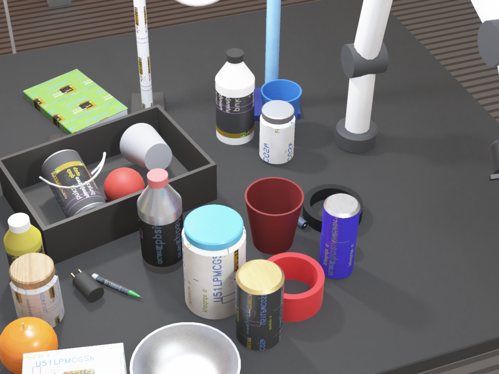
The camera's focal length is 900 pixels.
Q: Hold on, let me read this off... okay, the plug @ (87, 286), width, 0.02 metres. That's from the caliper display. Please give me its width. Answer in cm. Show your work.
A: Actual size = 2.0 cm (as stated)
There's nothing to calculate: the width is 2.0 cm.
